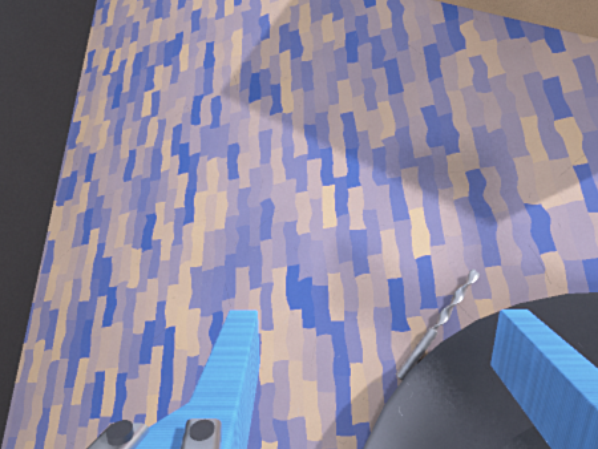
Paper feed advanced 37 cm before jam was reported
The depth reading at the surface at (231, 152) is 33 cm.
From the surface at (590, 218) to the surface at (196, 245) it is 26 cm.
